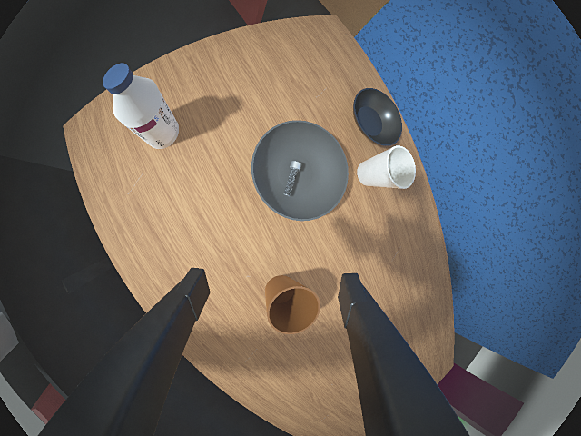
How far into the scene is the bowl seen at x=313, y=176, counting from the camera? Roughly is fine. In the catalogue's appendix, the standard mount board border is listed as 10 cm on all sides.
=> 37 cm
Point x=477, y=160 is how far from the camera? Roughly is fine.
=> 43 cm
